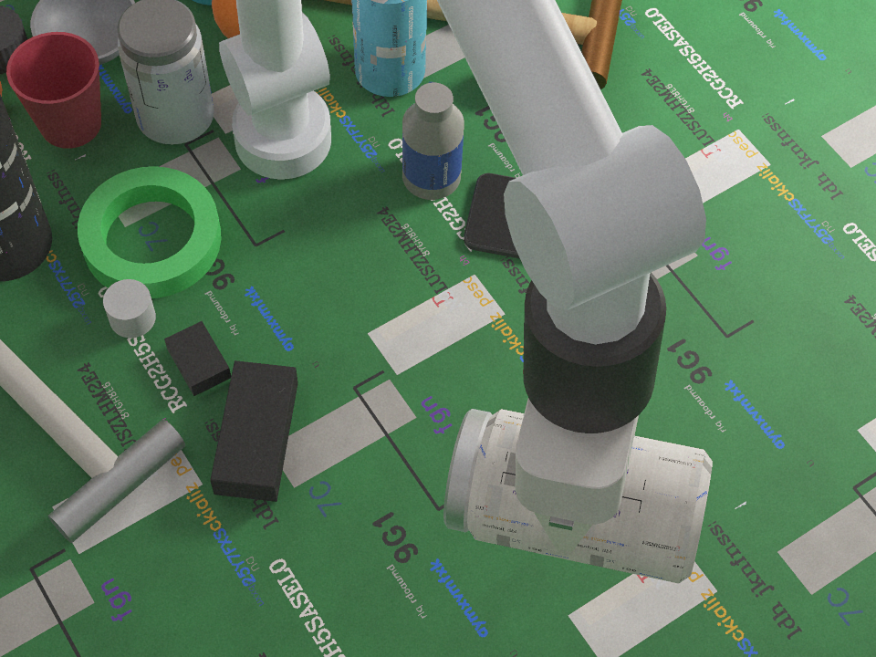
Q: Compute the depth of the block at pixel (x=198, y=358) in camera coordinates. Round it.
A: ~116 centimetres
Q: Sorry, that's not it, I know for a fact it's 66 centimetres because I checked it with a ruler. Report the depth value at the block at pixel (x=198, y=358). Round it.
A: 66 centimetres
